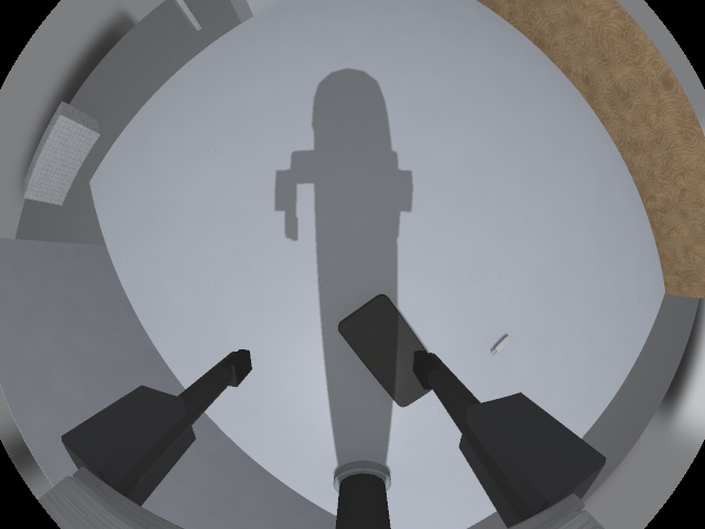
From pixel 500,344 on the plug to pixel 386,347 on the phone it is 160 mm.
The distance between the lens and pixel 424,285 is 285 mm.
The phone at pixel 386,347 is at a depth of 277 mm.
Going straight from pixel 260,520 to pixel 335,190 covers 705 mm.
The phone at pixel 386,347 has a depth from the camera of 277 mm.
